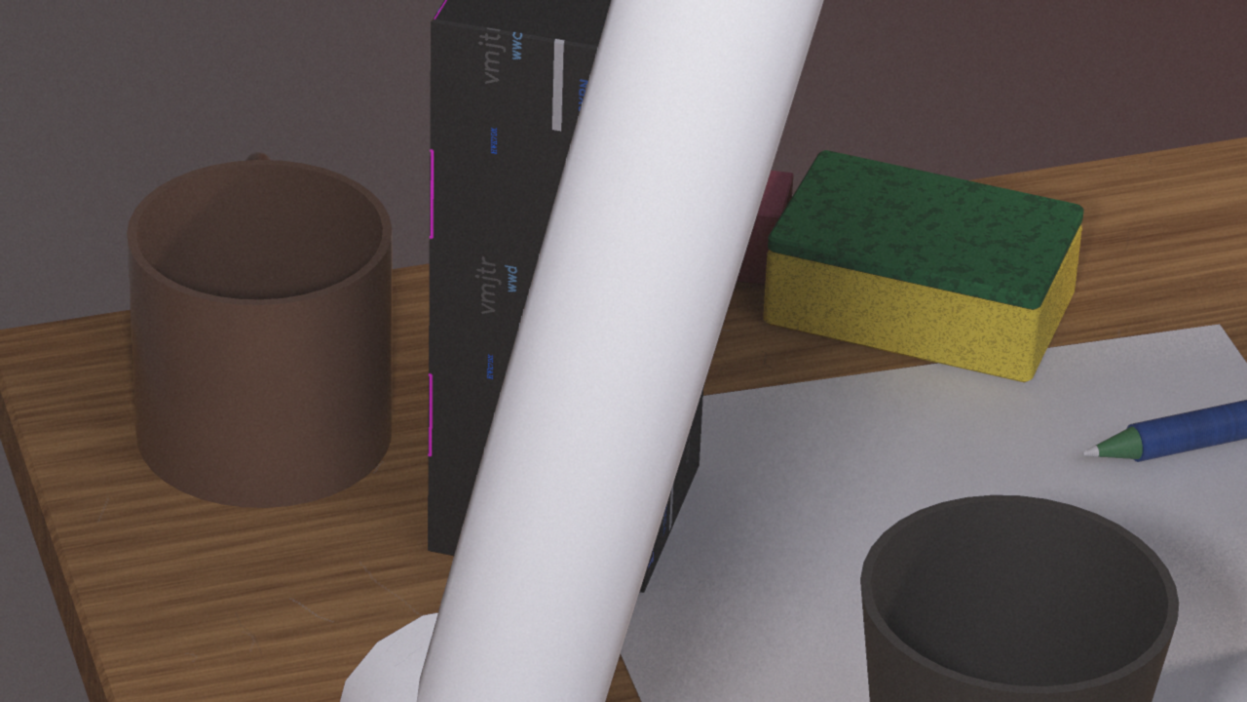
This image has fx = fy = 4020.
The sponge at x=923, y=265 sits 1.37 m from the camera.
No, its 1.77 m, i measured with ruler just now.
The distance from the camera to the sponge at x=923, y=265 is 1.77 m.
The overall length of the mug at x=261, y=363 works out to 0.15 m.
